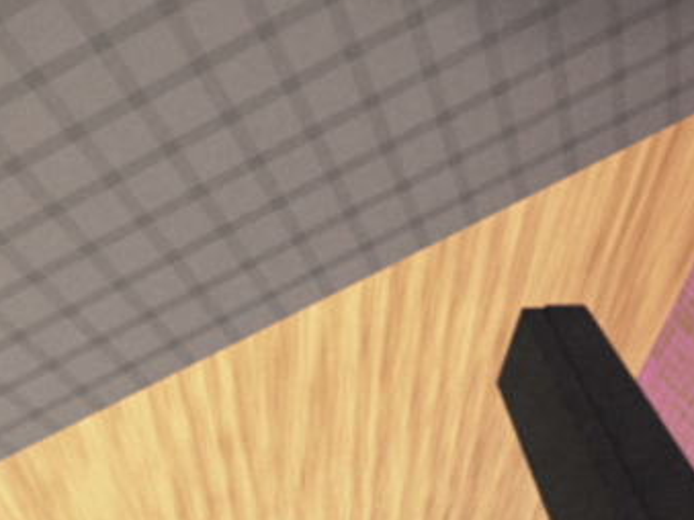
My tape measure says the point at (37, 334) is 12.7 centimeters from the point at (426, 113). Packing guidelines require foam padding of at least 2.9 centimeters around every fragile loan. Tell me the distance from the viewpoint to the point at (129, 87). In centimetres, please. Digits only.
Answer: 15.9
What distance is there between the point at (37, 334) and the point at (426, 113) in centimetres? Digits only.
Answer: 12.7
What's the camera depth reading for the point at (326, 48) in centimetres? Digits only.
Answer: 17.2
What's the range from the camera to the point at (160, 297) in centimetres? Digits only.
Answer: 21
